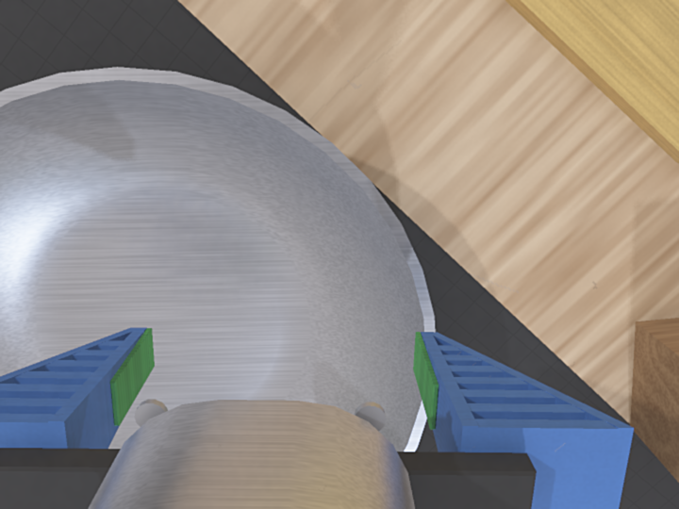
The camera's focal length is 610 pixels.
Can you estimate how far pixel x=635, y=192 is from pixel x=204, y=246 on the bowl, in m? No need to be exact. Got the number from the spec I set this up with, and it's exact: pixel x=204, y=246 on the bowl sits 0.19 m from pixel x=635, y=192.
0.19 m
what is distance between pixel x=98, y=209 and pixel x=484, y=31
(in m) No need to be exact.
around 0.18 m
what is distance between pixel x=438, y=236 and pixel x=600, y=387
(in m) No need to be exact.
around 0.11 m
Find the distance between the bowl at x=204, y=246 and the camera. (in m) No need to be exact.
around 0.26 m
